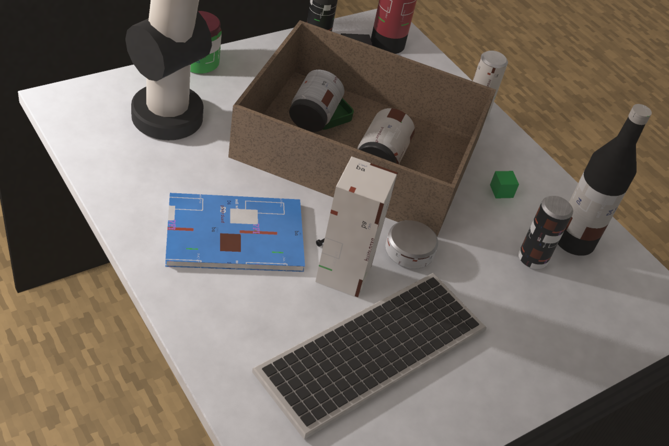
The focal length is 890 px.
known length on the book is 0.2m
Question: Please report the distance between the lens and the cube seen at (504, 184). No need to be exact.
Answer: About 1.5m

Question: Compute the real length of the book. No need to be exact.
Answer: 0.2m

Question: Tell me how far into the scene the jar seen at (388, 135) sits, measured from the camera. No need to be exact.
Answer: About 1.4m

